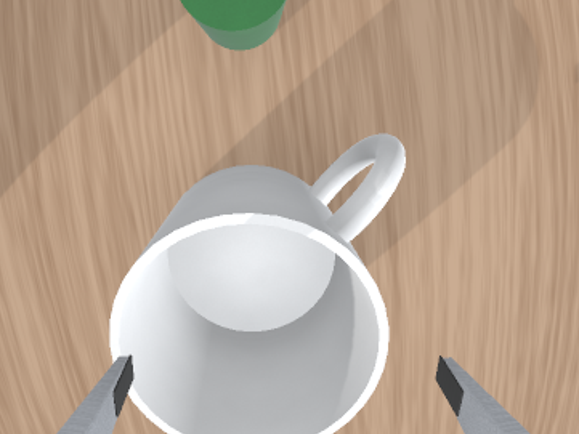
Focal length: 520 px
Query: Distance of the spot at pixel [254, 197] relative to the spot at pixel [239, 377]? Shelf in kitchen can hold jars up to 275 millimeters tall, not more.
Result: 85 millimeters.
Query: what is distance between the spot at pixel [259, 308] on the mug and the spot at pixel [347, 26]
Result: 137 millimeters.
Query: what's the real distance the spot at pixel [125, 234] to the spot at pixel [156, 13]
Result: 104 millimeters.
